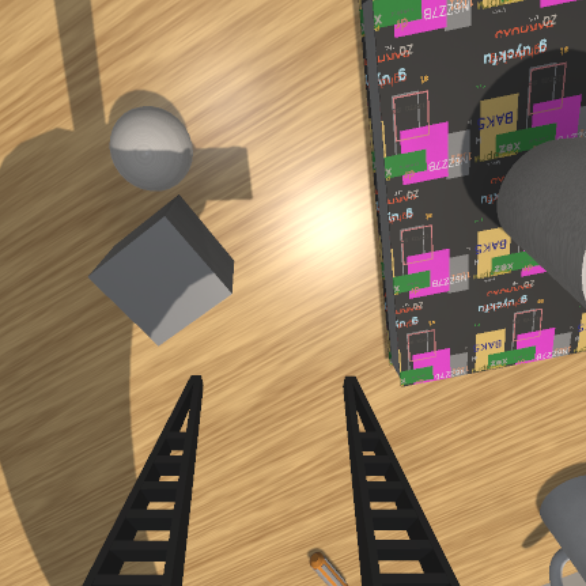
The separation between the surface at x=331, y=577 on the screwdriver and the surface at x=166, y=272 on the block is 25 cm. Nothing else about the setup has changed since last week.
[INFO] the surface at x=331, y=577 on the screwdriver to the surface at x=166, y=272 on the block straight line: 25 cm
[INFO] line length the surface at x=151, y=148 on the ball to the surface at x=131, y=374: 12.2 cm
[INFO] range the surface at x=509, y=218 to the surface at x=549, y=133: 3.7 cm
